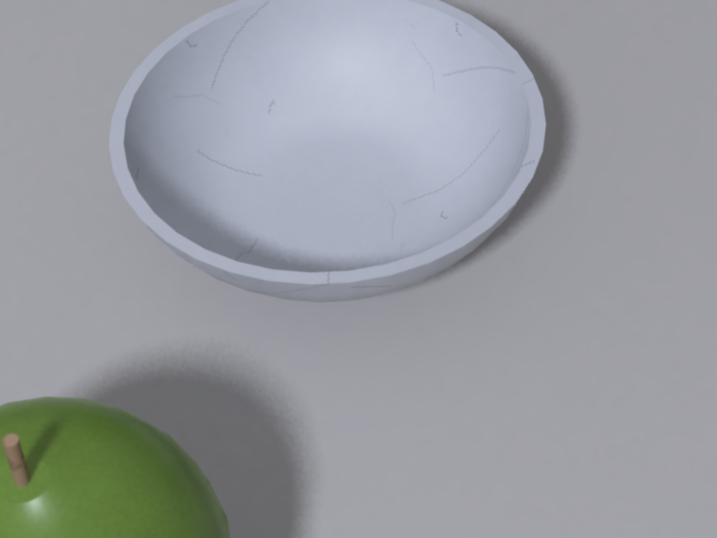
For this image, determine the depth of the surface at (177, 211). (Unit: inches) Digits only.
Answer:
14.9
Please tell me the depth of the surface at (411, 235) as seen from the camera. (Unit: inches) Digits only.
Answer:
15
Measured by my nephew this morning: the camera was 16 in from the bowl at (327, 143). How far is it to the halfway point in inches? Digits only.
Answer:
8
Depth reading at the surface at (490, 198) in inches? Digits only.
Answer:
14.9
